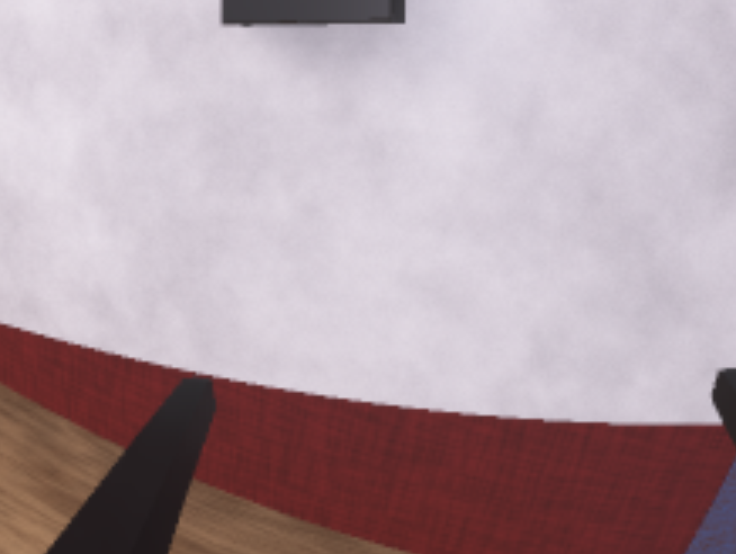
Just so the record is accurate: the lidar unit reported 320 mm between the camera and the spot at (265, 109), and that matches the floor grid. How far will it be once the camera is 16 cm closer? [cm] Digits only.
16
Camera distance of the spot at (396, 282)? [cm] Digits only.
33.3
